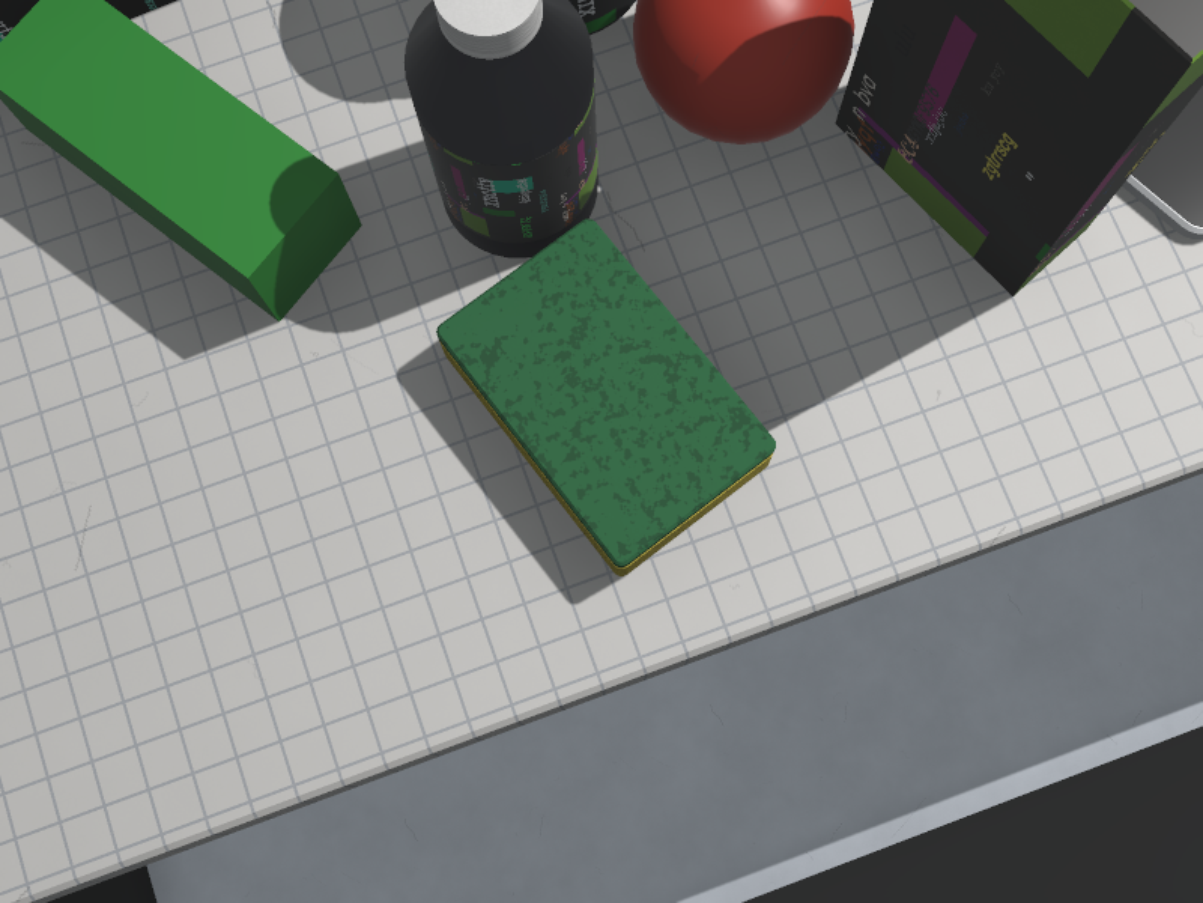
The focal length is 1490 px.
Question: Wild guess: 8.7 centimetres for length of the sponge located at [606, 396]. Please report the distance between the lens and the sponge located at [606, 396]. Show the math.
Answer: True size ≈ 10.4 cm
Endpoints: (512, 273), (701, 515)
Size in the image = √((701 - 512)² + (515 - 273)²) = 307 px
Depth = focal length · true size / size in the image = 1490 · 10.4 / 307 = 50.5 cm
